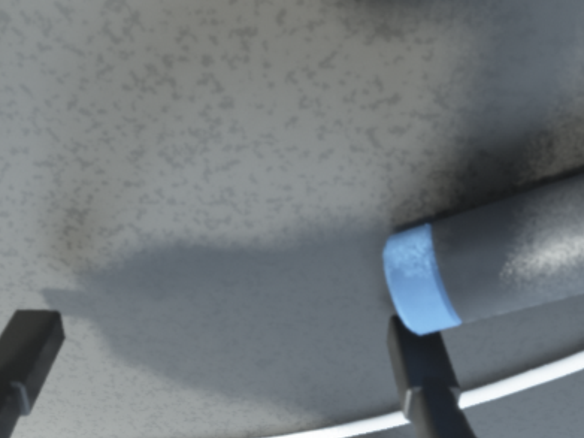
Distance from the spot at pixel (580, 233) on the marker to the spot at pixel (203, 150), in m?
I get 0.06 m.
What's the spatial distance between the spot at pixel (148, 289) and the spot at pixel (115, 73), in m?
Somewhere around 0.051 m.
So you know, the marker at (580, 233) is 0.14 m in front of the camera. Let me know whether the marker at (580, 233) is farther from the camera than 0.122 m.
yes
